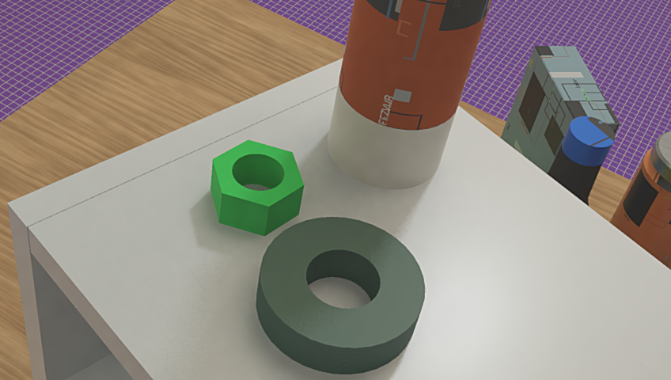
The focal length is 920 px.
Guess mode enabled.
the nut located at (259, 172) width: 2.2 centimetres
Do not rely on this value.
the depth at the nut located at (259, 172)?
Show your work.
Physical size ~ 4.3 cm
Edge pixels: (211, 175), (300, 200)
Size in the image = sqrt((300 - 211)**2 + (200 - 175)**2) = 92 px
Depth = focal length * physical size / size in the image = 920 * 4.3 / 92 = 43.0 cm
